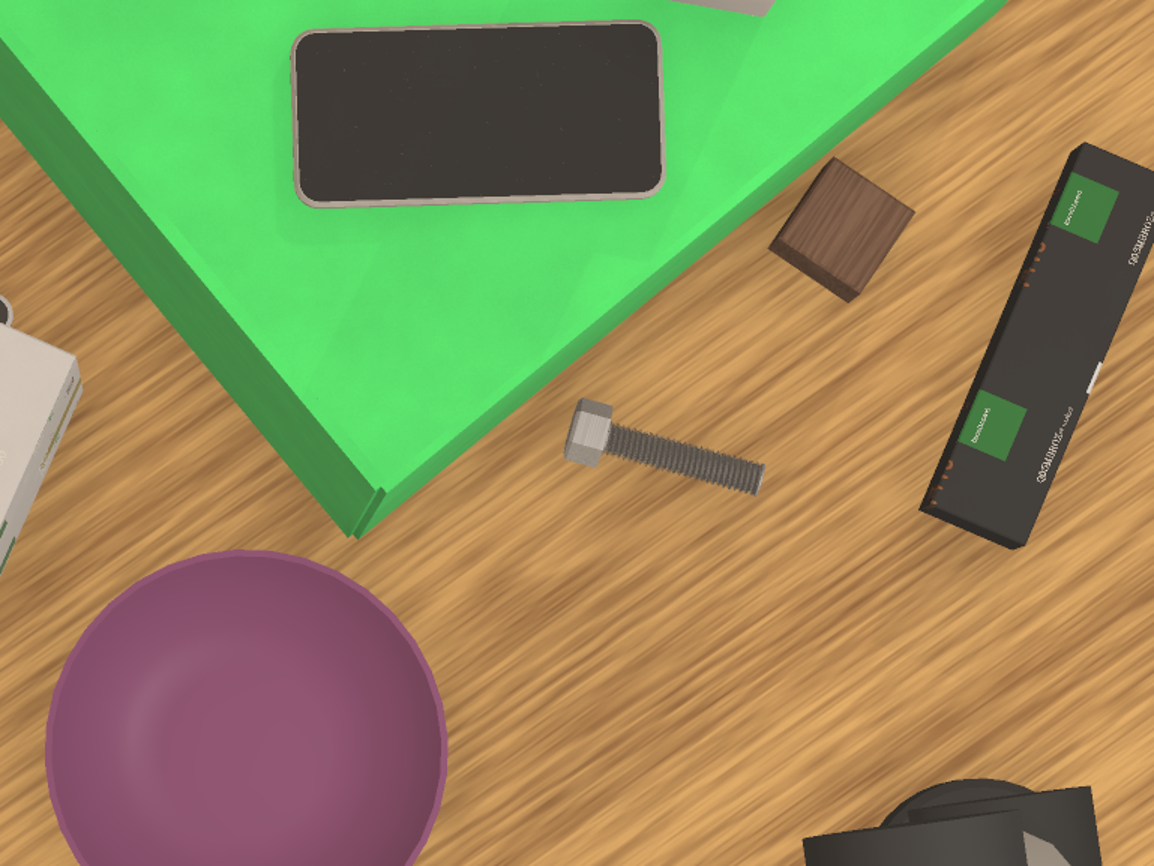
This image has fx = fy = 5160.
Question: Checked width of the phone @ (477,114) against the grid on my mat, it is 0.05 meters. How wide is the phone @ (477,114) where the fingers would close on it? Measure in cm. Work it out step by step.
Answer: True size = 5.0 cm (given)
Answer: 5.0 cm
